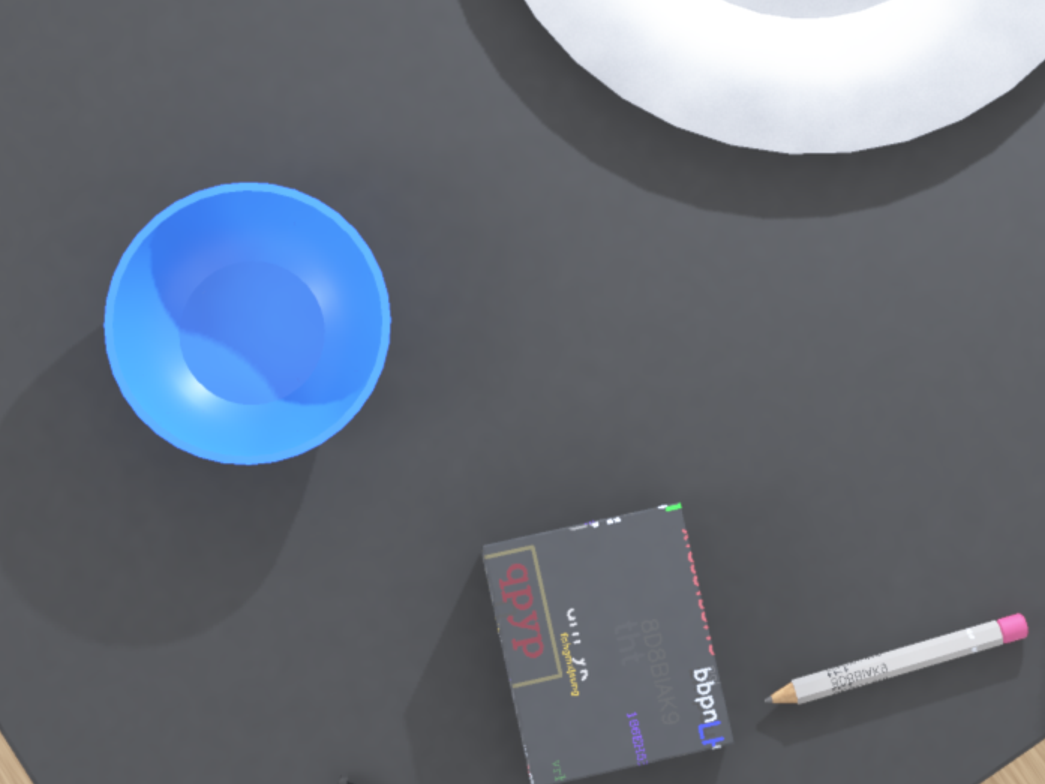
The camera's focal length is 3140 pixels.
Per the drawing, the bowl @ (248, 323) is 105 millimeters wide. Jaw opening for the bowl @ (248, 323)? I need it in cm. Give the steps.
Physical size = 10.5 cm (your figure)
There's nothing to calculate: the width is 10.5 cm.
